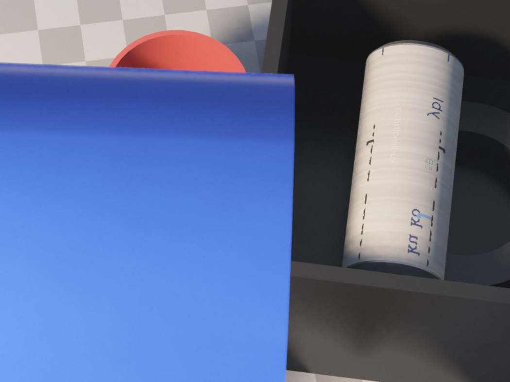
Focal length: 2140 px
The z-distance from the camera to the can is 1104 mm.
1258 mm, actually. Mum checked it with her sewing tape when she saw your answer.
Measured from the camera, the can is 1258 mm away.
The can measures 59 mm across.
